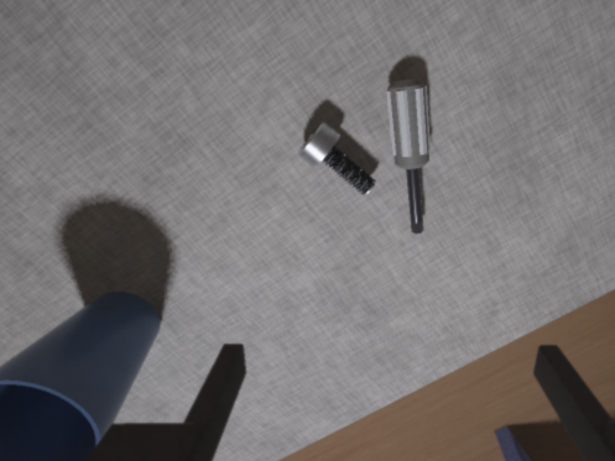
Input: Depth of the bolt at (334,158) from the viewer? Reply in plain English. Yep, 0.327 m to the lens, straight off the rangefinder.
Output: The range from the camera to the bolt at (334,158) is 0.327 m.
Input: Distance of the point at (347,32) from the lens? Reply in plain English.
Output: The camera sees the point at (347,32) at a depth of 0.31 m.
